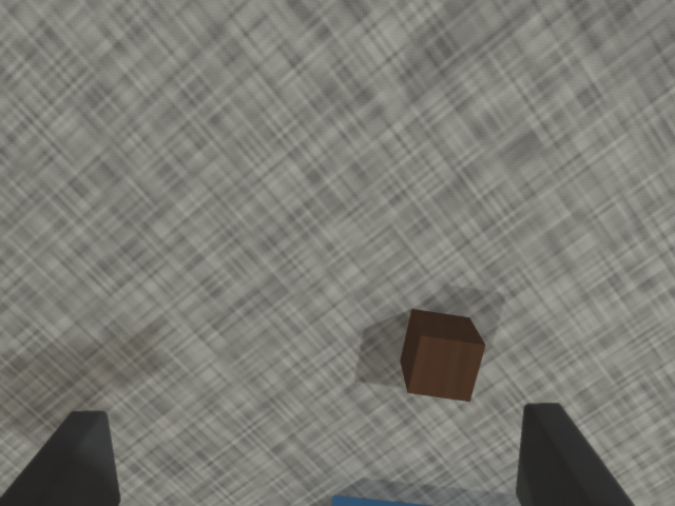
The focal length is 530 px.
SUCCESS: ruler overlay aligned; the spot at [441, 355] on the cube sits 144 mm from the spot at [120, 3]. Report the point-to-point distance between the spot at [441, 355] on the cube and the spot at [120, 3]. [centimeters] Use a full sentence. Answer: As the crow flies, the spot at [441, 355] on the cube to the spot at [120, 3] is 14.4 cm.
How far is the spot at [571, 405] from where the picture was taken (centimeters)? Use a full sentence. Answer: In camera coordinates, the spot at [571, 405] has a depth of 19.8 cm.
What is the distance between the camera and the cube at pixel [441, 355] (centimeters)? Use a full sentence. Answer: The distance from the camera to the cube at pixel [441, 355] is 16.9 cm.
